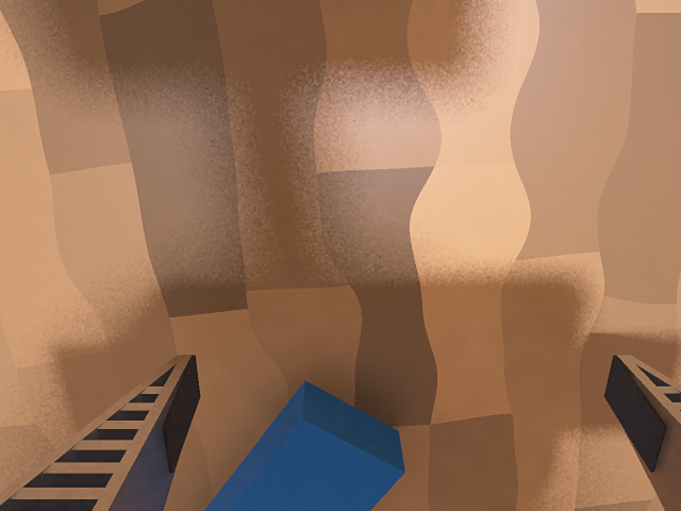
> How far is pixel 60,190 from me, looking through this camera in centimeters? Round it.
10 cm.
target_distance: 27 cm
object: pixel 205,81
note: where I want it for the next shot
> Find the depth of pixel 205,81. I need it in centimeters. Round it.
I'd say 9 cm.
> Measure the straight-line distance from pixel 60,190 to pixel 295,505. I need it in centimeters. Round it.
Looks like 7 cm.
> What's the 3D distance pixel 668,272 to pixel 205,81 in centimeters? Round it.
Straight line: 9 cm.
